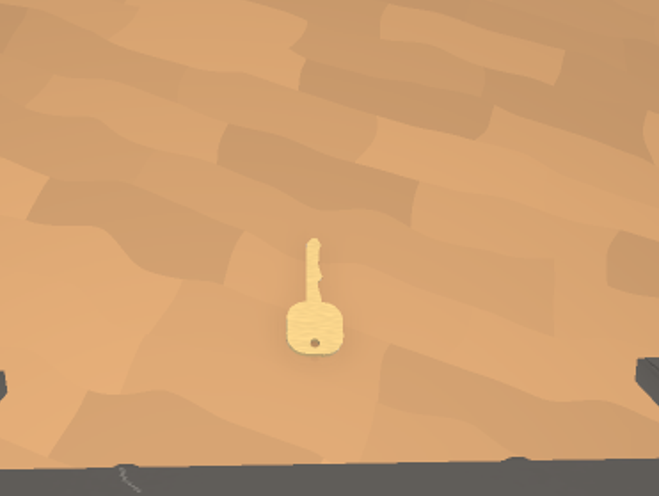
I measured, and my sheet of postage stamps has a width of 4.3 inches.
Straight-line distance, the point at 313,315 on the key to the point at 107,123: 5.6 inches.
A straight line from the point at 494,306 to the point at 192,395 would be 5.5 inches long.
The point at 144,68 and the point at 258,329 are 6.3 inches apart.
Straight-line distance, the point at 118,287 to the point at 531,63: 10.3 inches.
